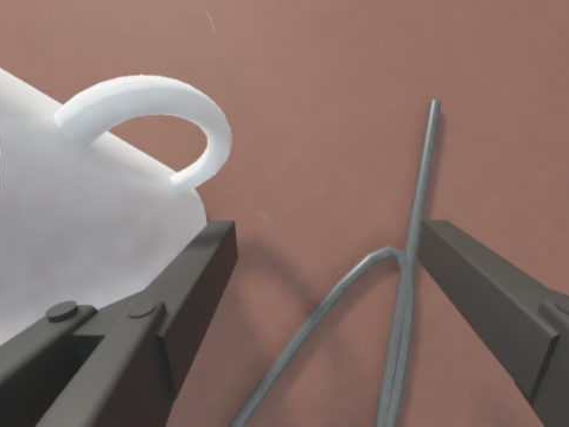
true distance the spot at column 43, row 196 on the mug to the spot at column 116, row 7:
7.3 inches
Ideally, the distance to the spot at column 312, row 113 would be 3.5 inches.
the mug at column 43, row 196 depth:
2.5 inches
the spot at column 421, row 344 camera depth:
5.7 inches
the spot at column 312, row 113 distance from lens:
6.5 inches
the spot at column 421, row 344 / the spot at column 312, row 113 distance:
5.6 inches
